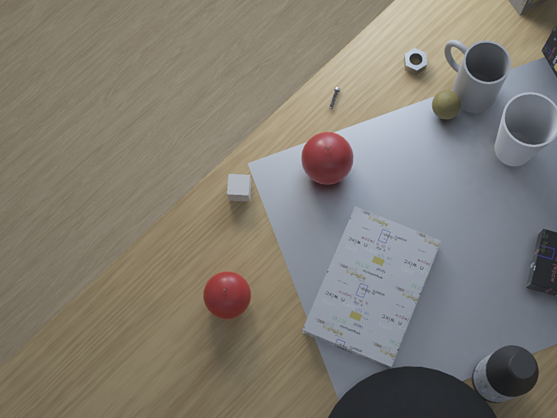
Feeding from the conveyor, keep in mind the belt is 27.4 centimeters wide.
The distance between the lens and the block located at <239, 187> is 124.4 centimeters.
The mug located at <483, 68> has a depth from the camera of 129.3 centimeters.
